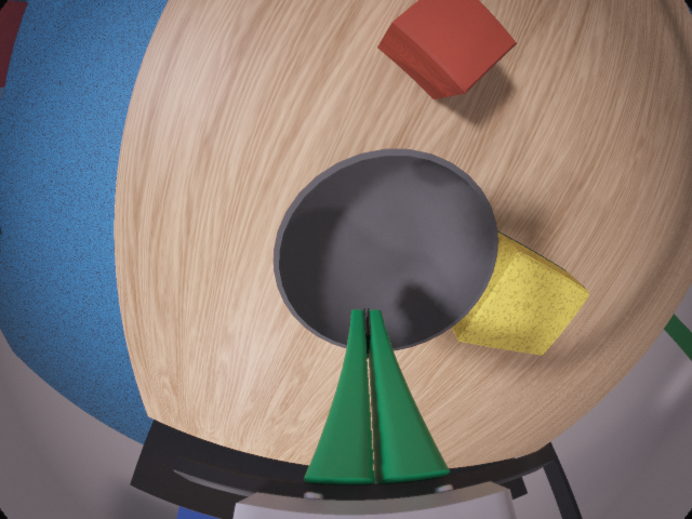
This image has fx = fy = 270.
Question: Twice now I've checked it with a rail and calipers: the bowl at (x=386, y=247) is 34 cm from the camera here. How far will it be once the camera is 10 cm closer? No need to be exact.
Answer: 24 cm

